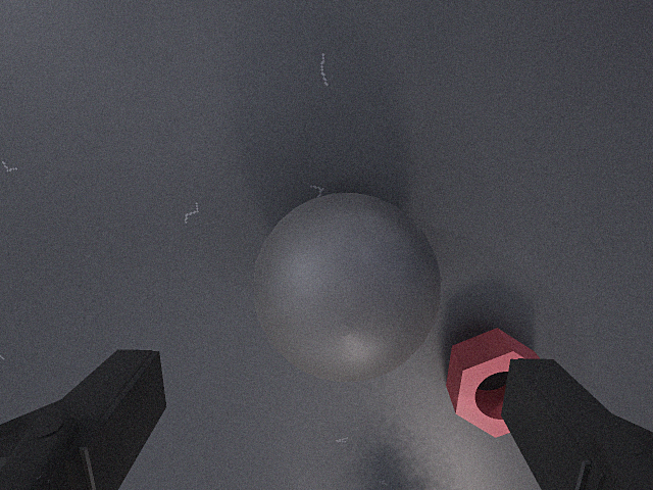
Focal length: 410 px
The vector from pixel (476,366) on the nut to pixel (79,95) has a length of 6.7 inches.
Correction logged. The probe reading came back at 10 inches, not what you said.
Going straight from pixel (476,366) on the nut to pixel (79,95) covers 10 inches.
